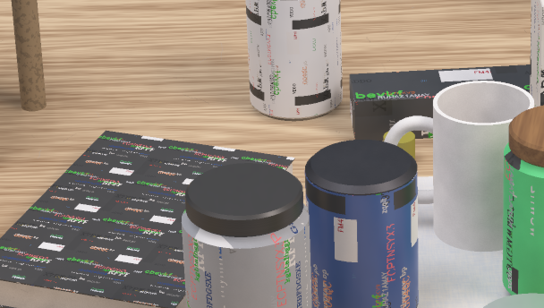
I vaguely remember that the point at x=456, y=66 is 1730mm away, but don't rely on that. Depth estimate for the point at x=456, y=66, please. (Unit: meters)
approx. 1.91 m

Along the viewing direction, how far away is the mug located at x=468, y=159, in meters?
approx. 1.6 m

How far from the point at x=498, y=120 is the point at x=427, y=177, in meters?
approx. 0.1 m

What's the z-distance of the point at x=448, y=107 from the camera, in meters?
approx. 1.65 m

